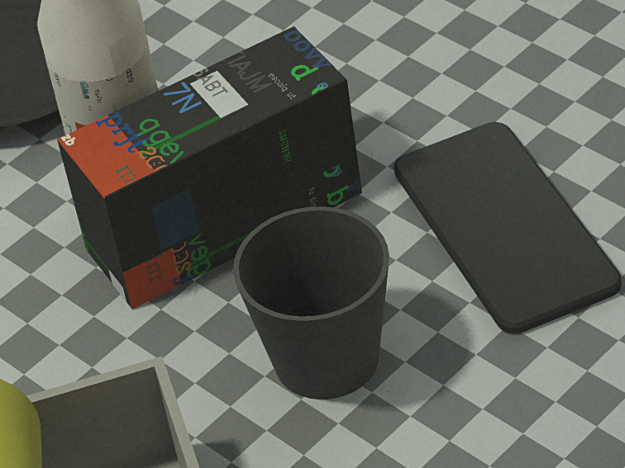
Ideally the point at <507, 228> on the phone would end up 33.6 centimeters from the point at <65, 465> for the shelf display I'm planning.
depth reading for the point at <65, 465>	119.9 centimeters
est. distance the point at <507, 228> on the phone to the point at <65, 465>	29.6 centimeters
